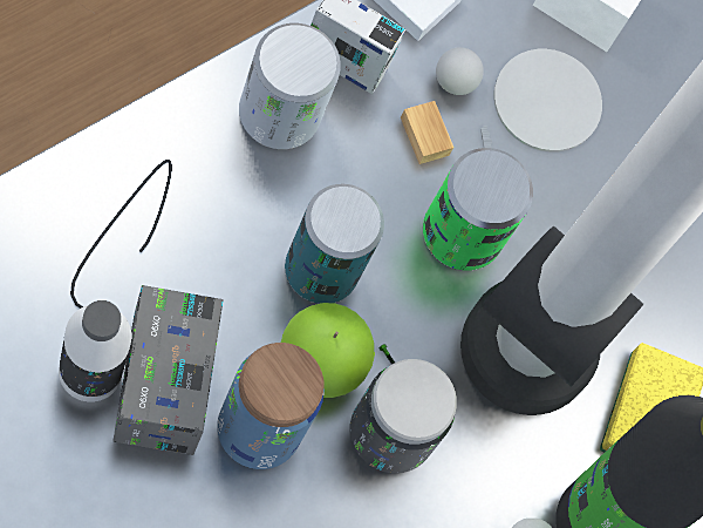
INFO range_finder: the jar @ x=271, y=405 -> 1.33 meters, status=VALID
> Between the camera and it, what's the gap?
1.33 meters
